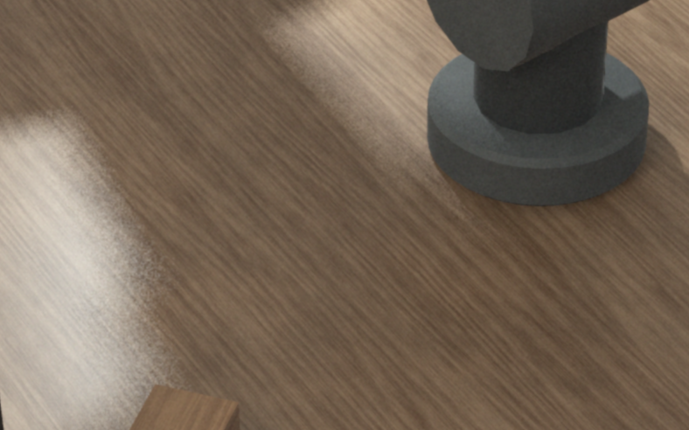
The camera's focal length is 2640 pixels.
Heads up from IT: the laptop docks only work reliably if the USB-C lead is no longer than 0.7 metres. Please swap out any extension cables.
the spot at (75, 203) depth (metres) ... 1.55
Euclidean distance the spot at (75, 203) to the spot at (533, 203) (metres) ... 0.27
